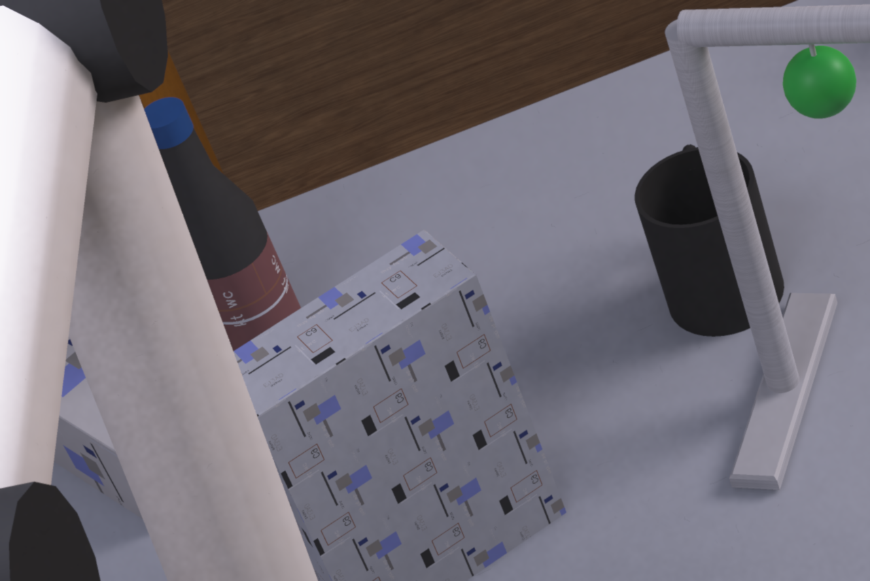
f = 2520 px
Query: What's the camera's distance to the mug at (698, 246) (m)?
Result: 1.57
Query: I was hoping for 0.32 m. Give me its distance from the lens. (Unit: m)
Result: 1.57
